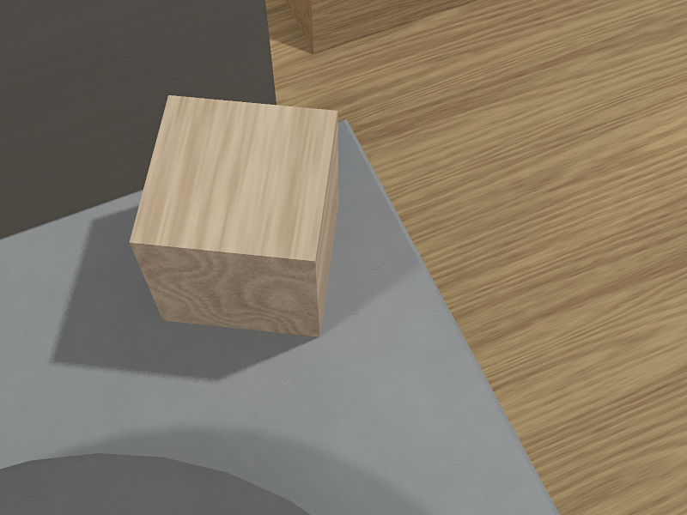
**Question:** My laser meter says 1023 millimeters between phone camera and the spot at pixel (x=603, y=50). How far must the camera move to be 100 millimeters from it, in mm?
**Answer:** 923 millimeters

